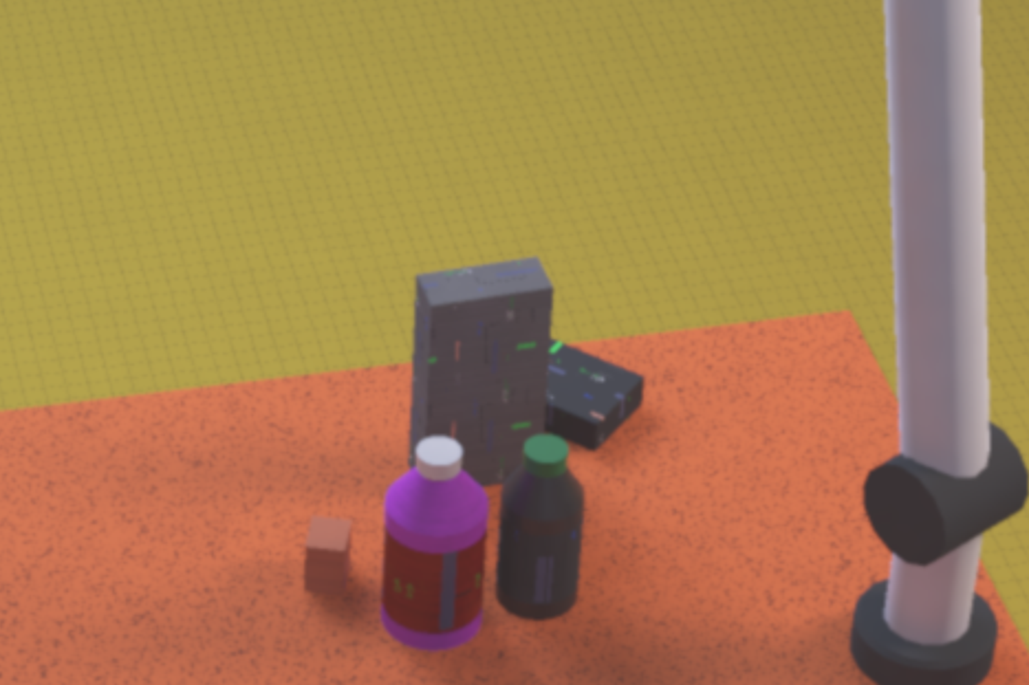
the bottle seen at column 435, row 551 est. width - 0.07 meters.
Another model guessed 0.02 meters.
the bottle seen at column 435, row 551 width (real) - 0.07 meters.
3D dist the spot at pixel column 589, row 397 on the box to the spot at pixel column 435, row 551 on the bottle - 0.28 meters.
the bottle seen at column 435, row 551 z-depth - 2.66 meters.
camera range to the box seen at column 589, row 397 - 2.88 meters.
